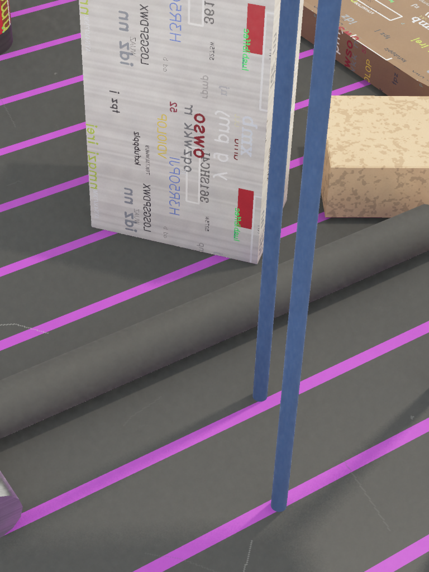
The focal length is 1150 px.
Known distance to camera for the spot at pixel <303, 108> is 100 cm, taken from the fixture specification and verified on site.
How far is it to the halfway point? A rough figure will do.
Going by the figure you gave, it's 50 cm.
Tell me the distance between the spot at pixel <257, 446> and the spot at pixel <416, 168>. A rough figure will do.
Straight line: 26 cm.
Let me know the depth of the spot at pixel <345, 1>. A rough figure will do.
114 cm.
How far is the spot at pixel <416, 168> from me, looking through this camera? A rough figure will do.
The camera is 85 cm from the spot at pixel <416, 168>.
